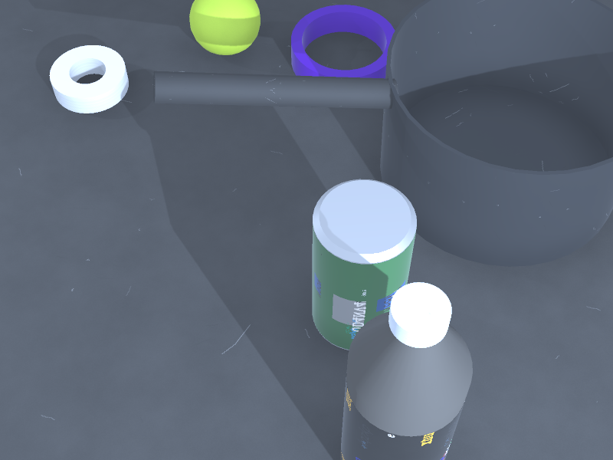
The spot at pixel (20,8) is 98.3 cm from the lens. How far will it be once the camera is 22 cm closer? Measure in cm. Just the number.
76.3

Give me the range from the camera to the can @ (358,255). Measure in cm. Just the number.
62

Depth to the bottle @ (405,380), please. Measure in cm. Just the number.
51.8

